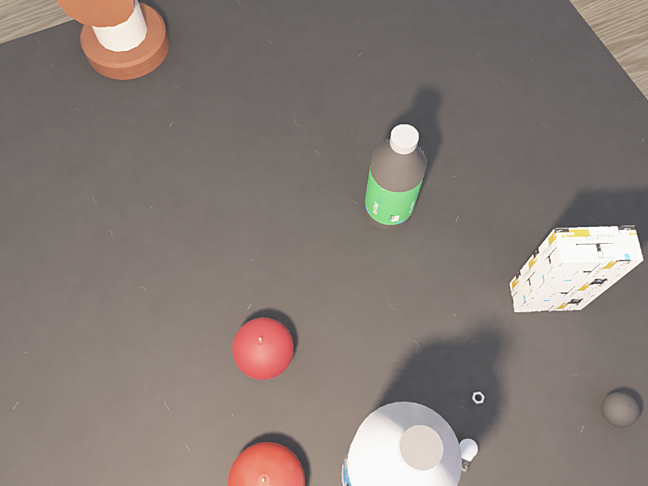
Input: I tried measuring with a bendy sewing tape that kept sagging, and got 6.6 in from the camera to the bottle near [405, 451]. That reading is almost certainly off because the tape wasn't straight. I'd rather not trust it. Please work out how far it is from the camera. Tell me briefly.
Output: It's roughly 17.4 in from the lens.
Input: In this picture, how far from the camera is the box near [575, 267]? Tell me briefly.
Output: The camera is 26.2 in from the box near [575, 267].
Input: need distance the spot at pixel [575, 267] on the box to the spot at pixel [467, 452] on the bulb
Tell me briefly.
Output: Around 9.4 in, point to point.
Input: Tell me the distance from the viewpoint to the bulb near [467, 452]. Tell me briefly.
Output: I'd estimate 28.4 in.
